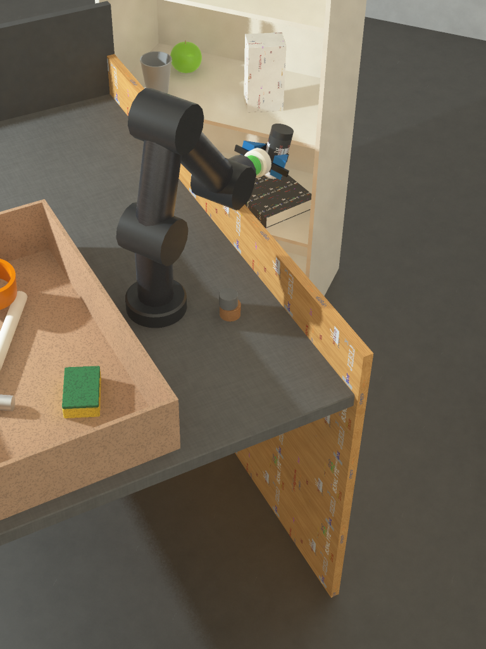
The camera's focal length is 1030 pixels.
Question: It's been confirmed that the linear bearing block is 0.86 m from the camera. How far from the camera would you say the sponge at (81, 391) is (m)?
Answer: 1.77

